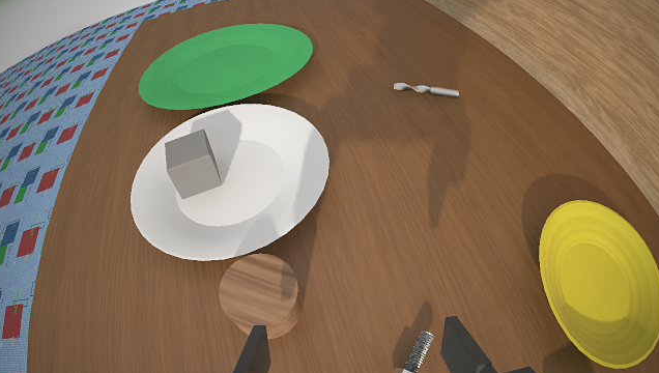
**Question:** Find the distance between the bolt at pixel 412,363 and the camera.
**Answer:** 16.8 centimeters

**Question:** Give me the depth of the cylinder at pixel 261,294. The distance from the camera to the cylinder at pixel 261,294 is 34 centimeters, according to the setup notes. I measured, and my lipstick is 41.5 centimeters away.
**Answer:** 34 centimeters

